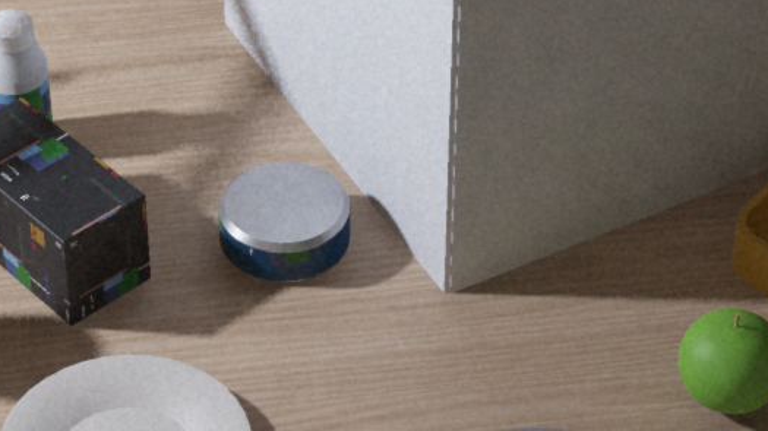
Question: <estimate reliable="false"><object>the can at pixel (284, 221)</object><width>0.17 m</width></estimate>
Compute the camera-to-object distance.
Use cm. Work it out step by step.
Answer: True span ~ 8.2 cm
Edges: (220, 222), (348, 222)
Span in the image = 348 - 220 = 128 px
Focal length ~ 2750 px
Distance = focal length * true span / span in the image = 2750 * 8.2 / 128 = 176.2 cm
